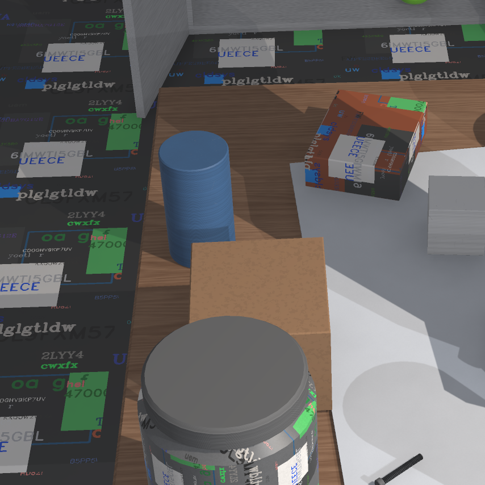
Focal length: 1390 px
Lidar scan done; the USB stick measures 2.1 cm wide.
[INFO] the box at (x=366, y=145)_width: 7.6 cm
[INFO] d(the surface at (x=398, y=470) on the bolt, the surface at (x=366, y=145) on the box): 28.6 cm
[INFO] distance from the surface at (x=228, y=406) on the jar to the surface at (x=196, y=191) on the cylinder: 26.3 cm
